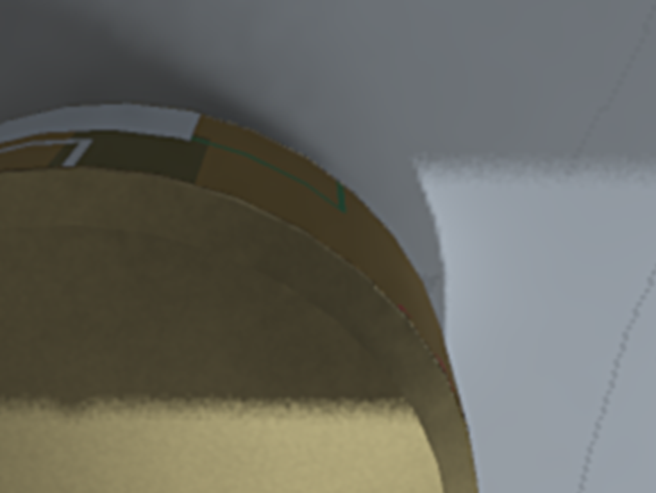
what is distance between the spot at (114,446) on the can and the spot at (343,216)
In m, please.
about 0.036 m
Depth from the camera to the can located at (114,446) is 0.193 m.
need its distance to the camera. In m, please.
0.193 m
